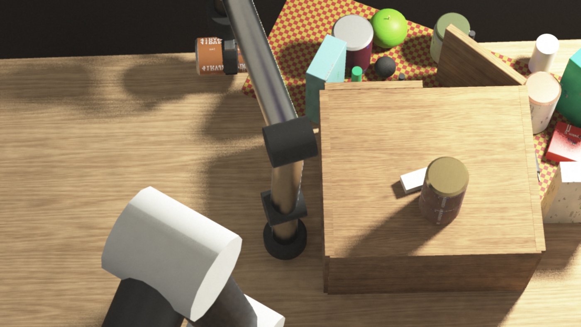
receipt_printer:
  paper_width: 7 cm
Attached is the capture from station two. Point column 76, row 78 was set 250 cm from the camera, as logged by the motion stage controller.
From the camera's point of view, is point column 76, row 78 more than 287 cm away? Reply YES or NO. NO
